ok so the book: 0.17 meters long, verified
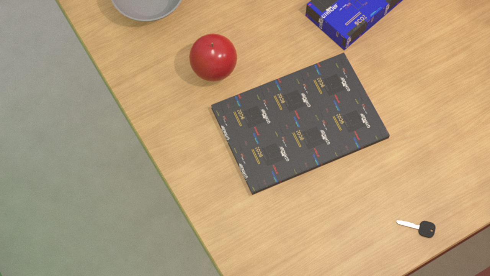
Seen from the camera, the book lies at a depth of 1 meter.
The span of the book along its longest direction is 0.17 meters.
